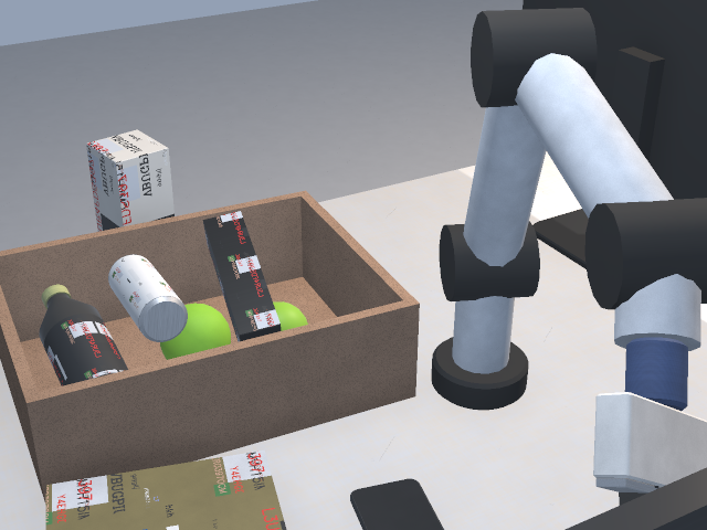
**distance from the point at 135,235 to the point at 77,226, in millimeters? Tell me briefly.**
~2370 mm

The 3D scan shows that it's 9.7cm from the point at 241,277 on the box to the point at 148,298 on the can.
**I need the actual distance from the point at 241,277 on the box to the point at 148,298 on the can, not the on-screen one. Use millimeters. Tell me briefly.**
97 mm

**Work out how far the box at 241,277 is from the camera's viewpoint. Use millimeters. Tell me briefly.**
The depth is 1038 mm.

